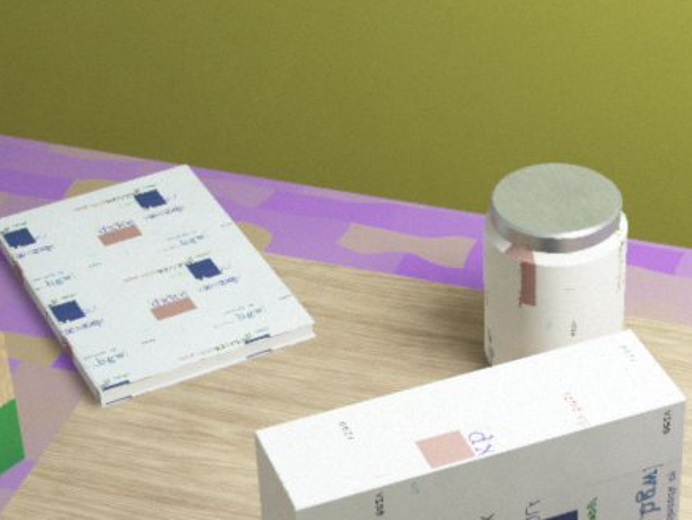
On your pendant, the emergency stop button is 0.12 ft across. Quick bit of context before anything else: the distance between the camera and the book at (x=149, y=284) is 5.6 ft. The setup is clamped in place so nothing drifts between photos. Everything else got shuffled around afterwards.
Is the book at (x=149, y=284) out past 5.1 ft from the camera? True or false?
True
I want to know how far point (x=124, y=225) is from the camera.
Around 5.8 ft
